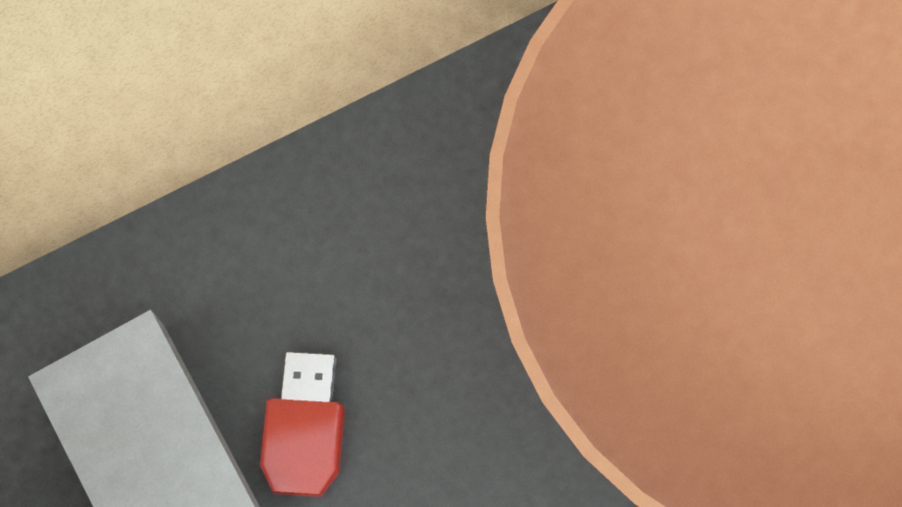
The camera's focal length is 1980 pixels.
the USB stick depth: 47.6 centimeters
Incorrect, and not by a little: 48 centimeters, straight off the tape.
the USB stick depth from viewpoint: 48 centimeters
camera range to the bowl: 50.2 centimeters
